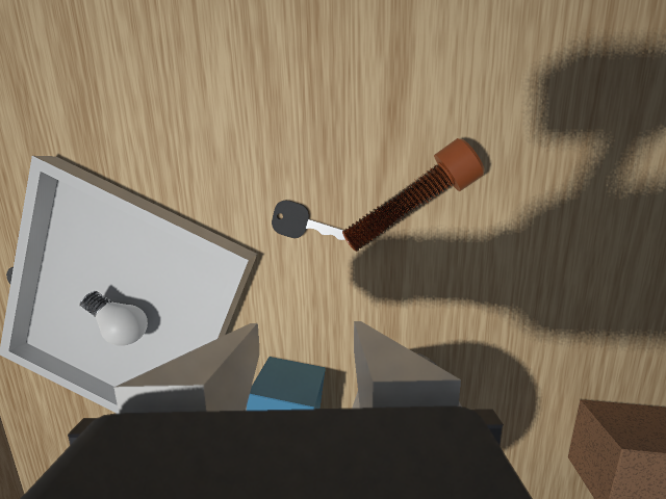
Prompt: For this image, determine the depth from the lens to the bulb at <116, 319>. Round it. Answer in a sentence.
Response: The range from the camera to the bulb at <116, 319> is 22 centimeters.

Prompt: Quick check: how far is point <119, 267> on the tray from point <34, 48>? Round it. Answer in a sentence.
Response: A straight line from point <119, 267> on the tray to point <34, 48> would be 15 centimeters long.

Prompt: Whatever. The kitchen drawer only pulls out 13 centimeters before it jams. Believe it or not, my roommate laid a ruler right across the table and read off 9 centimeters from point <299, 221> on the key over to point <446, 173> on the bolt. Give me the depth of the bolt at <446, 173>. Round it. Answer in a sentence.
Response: The distance from the camera to the bolt at <446, 173> is 17 centimeters.

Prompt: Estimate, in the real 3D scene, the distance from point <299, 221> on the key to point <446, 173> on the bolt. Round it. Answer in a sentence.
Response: Measured in 3D, the distance from point <299, 221> on the key to point <446, 173> on the bolt is 9 centimeters.

